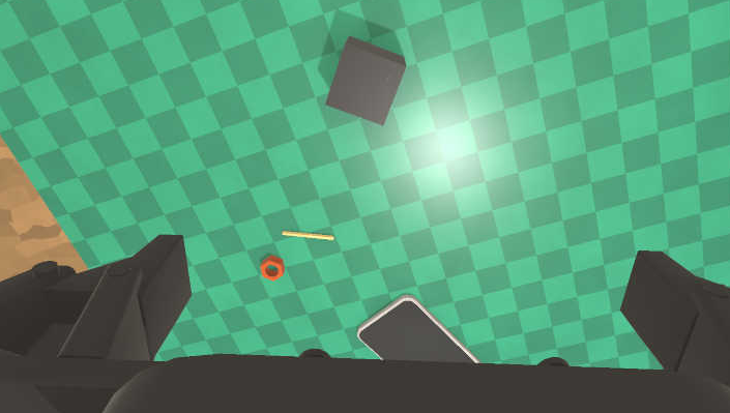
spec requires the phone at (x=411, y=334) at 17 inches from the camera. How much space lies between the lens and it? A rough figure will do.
19 inches
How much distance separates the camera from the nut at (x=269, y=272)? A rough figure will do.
18 inches
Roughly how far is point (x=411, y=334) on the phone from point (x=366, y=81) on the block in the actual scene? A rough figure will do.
10 inches
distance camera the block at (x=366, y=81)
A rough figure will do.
14 inches
